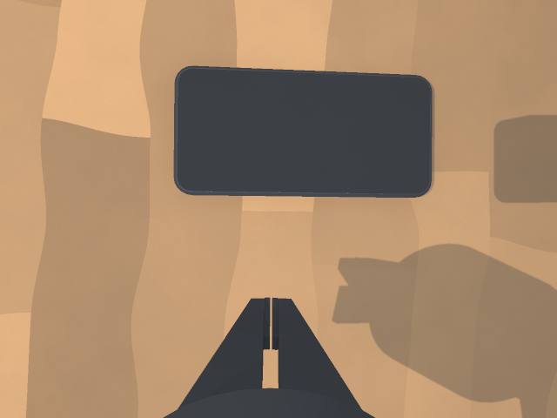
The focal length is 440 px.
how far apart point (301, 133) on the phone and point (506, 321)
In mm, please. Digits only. 164
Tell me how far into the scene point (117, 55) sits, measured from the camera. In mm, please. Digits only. 238
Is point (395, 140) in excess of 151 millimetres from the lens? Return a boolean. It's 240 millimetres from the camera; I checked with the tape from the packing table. true
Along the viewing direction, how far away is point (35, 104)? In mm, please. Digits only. 229
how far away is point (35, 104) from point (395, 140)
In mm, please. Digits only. 191
